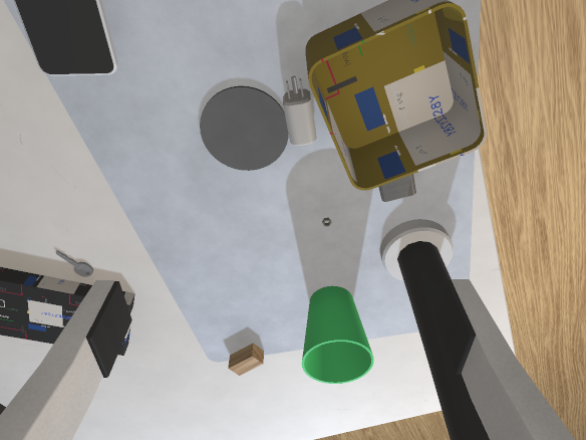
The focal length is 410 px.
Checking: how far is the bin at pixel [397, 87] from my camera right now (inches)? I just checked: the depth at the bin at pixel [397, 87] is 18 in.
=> 18 in from the camera.
